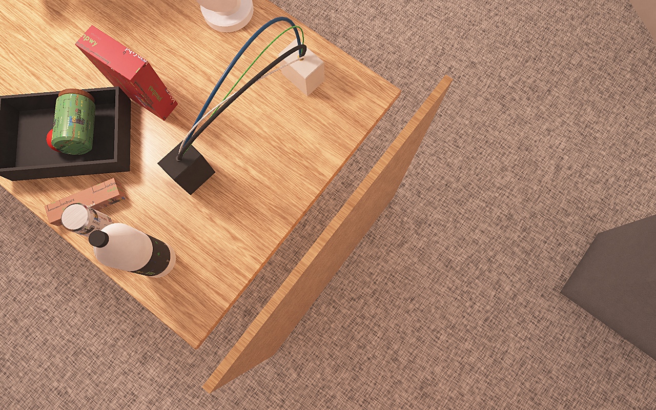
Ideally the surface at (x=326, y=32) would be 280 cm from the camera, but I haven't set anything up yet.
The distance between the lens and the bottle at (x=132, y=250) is 92 cm.
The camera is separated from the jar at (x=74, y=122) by 111 cm.
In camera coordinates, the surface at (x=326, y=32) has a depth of 233 cm.
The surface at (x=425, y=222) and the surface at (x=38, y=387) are 177 cm apart.
